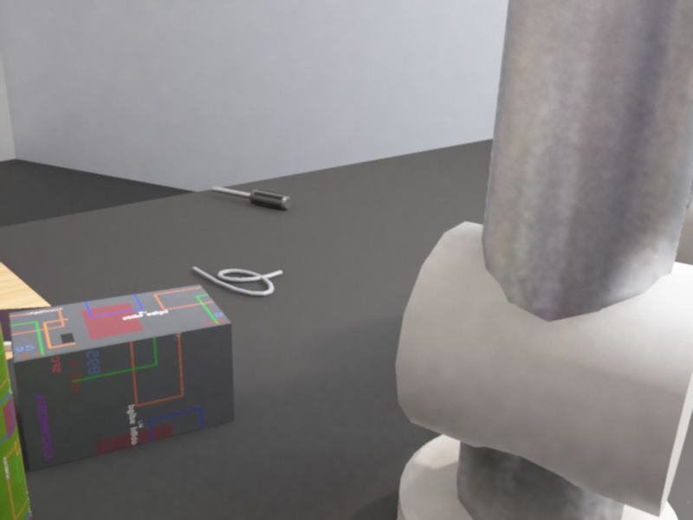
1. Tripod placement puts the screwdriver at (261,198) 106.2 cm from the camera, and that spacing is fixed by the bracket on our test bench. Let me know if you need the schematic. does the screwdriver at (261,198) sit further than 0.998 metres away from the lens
yes
